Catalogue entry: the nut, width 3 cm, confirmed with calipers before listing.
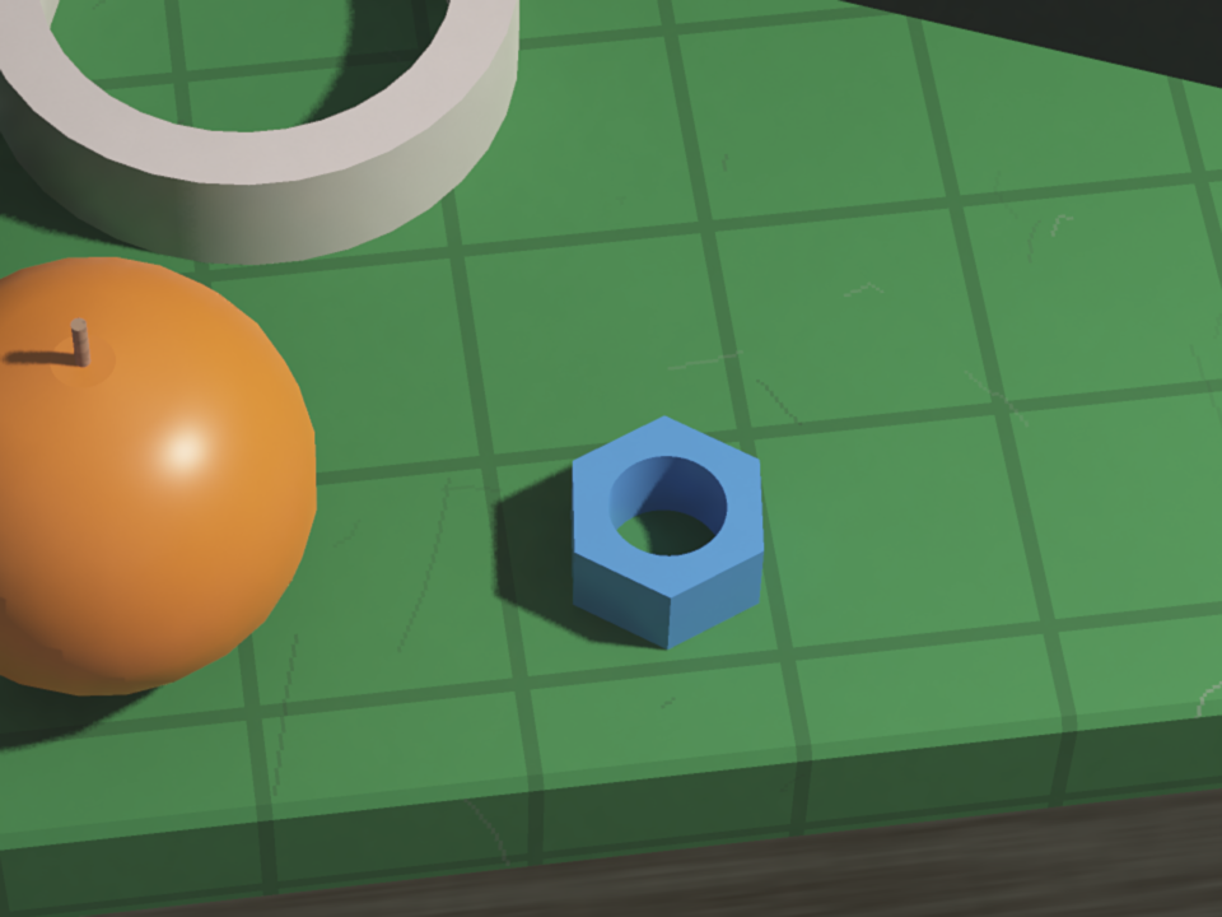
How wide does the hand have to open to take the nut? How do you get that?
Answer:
Real span ≈ 3.0 cm (from the question)
No estimate is needed, so the answer is 3.0 cm.
